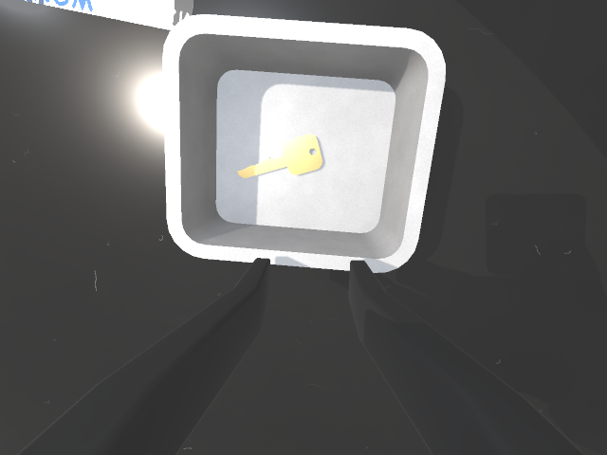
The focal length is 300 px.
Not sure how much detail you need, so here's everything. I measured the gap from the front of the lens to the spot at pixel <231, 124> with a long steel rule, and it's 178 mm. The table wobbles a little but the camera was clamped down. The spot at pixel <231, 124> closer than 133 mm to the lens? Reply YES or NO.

NO

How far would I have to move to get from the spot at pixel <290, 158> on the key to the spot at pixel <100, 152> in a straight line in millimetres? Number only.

121

